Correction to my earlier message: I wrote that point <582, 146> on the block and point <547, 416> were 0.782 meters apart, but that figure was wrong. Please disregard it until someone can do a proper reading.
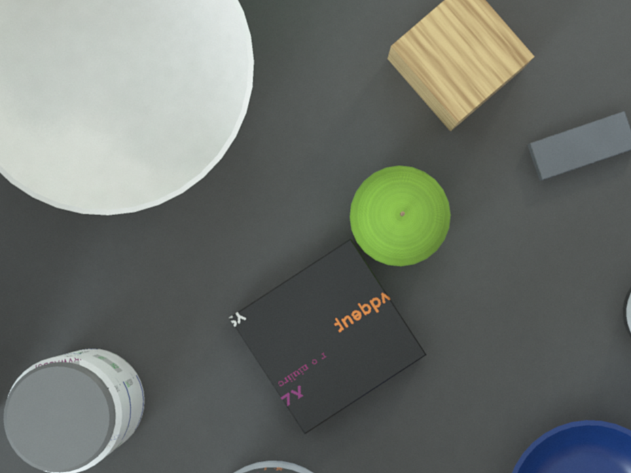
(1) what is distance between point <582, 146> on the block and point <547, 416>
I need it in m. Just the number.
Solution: 0.169
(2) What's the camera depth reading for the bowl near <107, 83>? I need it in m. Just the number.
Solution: 1.124
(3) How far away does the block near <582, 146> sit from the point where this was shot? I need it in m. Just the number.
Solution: 1.112
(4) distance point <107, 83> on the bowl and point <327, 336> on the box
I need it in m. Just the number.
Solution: 0.209
